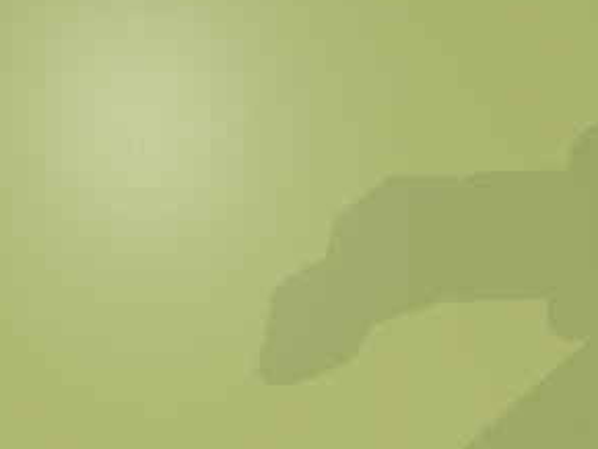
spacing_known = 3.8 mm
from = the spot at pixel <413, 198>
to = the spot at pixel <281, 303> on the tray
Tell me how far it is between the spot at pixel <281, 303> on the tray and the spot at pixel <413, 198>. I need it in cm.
That 3.8 mm doesn't fit this picture. I'd estimate 3.8 cm.
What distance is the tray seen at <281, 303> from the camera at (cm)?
24.8 cm
